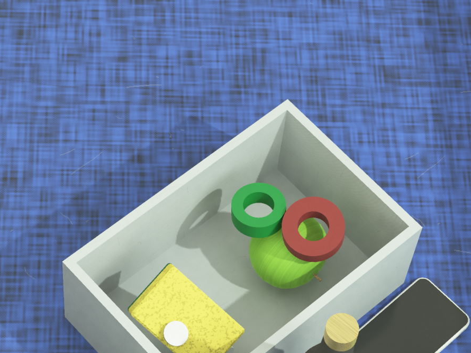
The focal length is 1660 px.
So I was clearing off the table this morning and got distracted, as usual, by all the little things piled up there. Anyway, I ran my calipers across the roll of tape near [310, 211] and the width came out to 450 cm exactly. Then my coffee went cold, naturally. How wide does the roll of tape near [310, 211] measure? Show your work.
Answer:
450 cm can't be right, so I'll go by the picture.
Distance ≈ 167.0 cm
Opposite edges: (281, 229), (344, 229)
Size in pixels = 344 − 281 = 63 px
Real size = distance × size in pixels ÷ focal length = 167.0 × 63 ÷ 1660 = 6.3 cm
